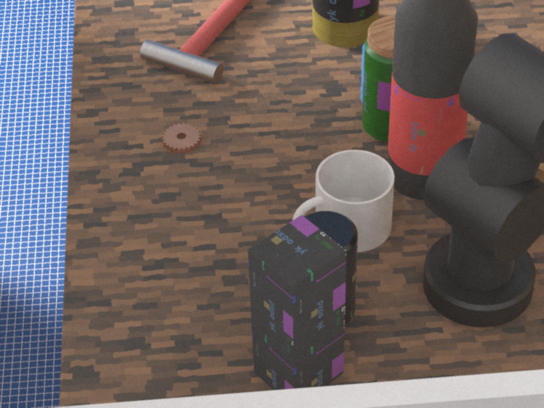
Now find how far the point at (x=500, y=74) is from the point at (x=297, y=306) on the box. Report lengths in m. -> Approximately 0.29 m.
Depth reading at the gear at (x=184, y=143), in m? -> Approximately 1.65 m.
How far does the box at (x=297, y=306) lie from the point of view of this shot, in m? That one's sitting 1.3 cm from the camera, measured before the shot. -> About 1.27 m, going by the photo. Is 1.3 cm a typo?
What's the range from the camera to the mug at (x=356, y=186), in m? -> Approximately 1.57 m.
